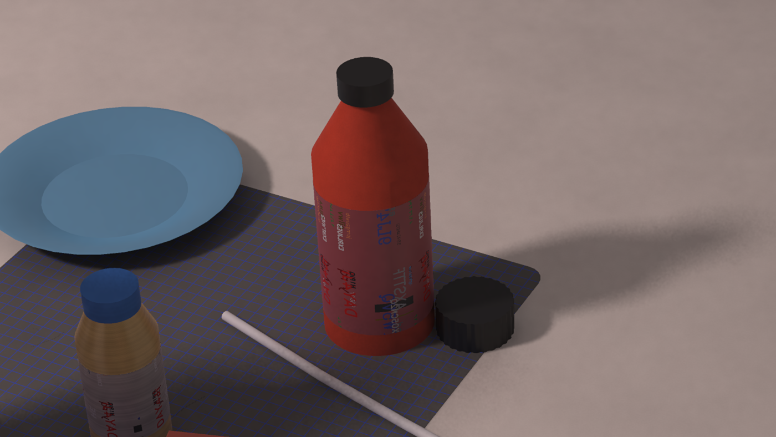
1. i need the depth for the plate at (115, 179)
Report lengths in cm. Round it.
Approximately 133 cm
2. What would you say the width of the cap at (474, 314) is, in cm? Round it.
Approximately 4 cm
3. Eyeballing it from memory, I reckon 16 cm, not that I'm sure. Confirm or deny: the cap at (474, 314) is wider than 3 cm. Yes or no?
Yes
